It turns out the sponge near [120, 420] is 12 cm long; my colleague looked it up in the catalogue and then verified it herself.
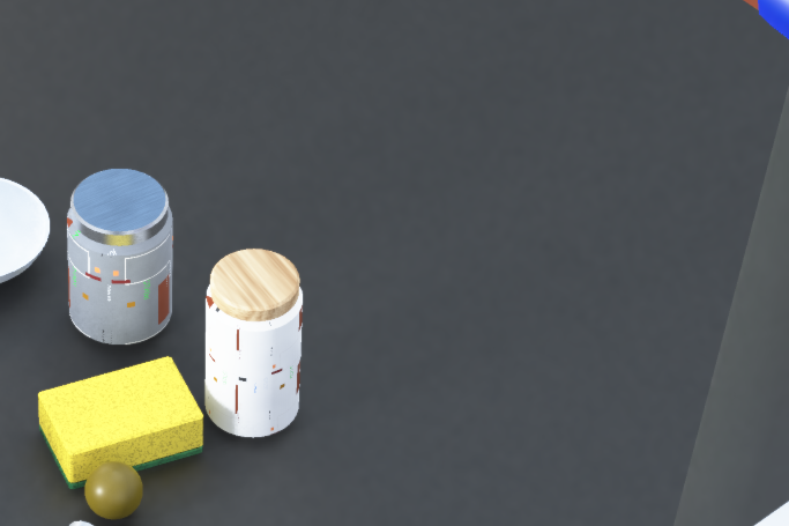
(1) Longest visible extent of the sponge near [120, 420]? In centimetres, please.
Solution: 12 cm
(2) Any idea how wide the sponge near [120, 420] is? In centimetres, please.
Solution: 8 cm
